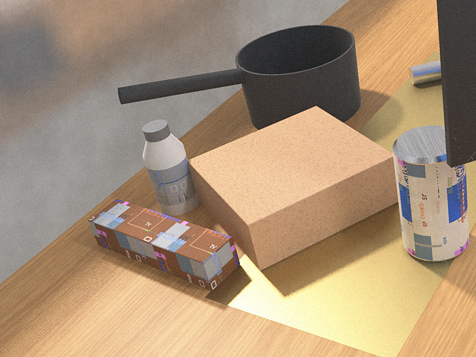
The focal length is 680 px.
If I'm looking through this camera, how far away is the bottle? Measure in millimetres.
789 millimetres

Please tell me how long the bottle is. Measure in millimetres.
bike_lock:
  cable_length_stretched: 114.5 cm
118 millimetres

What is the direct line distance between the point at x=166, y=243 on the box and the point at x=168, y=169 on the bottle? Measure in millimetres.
110 millimetres

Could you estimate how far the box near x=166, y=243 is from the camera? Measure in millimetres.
712 millimetres

